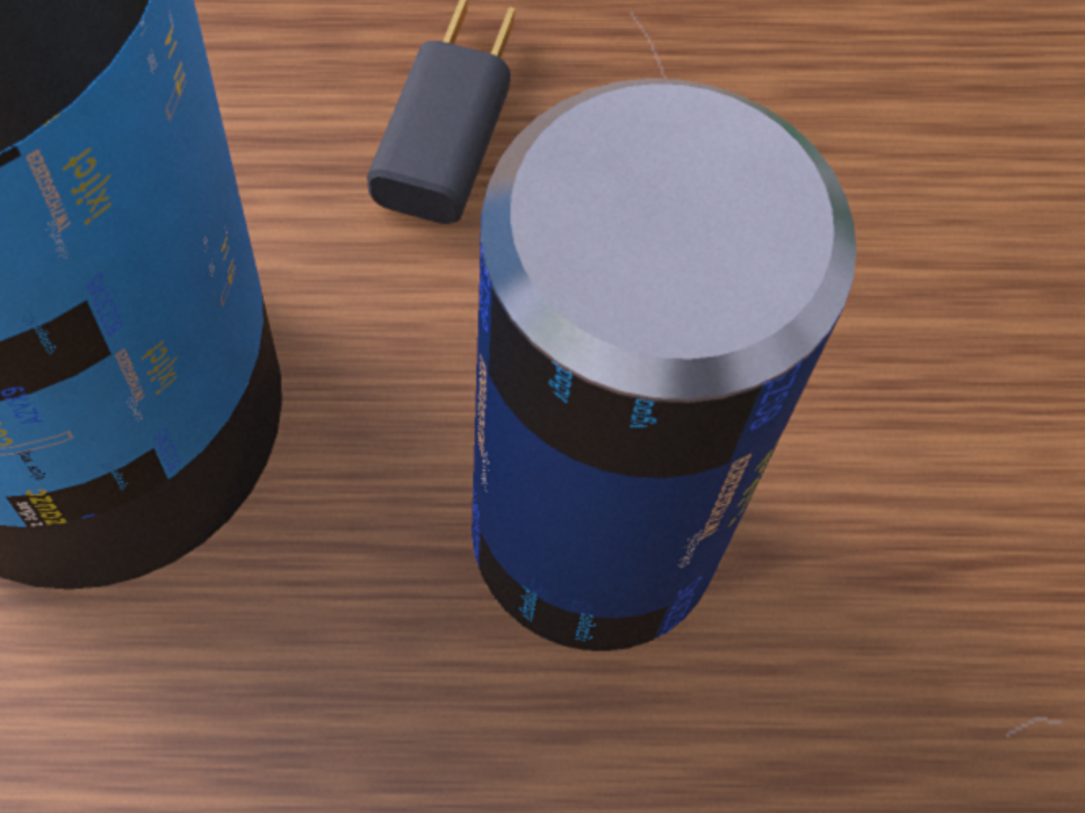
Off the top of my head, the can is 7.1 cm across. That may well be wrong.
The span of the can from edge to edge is 5.2 cm.
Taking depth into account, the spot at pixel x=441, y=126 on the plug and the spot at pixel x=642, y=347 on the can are 16.9 cm apart.
